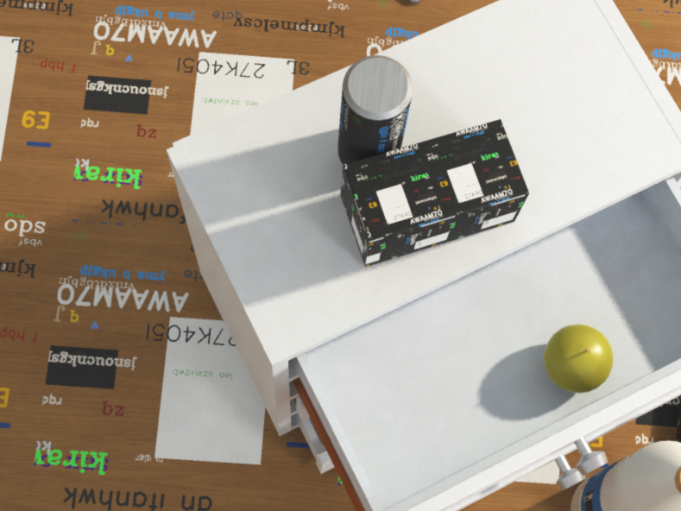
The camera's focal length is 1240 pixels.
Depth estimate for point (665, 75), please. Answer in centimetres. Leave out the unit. 150.3
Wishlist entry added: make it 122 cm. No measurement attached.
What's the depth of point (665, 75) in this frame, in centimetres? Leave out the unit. 150.3
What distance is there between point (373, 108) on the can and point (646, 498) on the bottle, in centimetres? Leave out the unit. 44.9
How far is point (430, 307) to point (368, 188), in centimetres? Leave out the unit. 18.2
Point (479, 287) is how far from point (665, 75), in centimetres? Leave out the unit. 53.7
